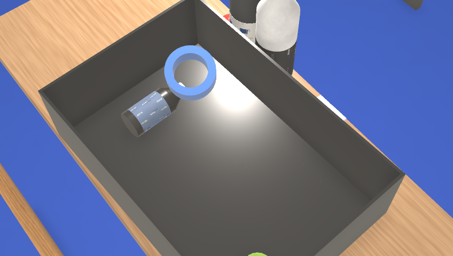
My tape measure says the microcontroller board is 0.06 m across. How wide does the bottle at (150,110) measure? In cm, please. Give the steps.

Depth ~ 133.1 cm
Opposite edges: (143, 98), (159, 121)
Size in the image = sqrt((159 - 143)**2 + (121 - 98)**2) = 28 px
Focal length ~ 620 px
True size = depth * size in the image / focal length = 133.1 * 28 / 620 = 6.0 cm
